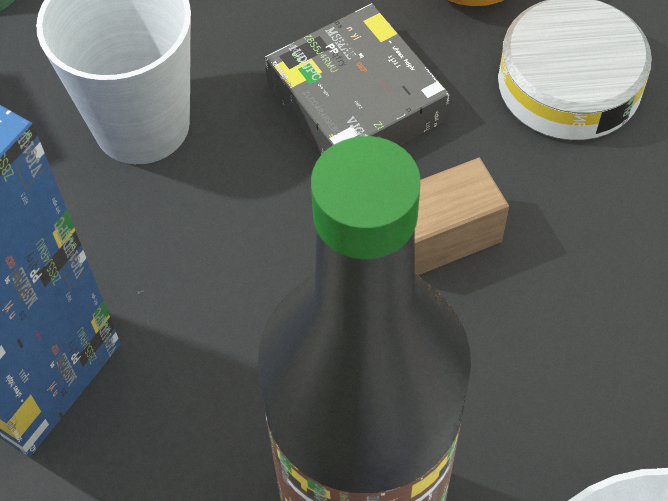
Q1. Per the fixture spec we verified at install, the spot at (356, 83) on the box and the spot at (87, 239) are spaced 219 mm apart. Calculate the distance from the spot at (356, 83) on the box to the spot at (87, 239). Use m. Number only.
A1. 0.219

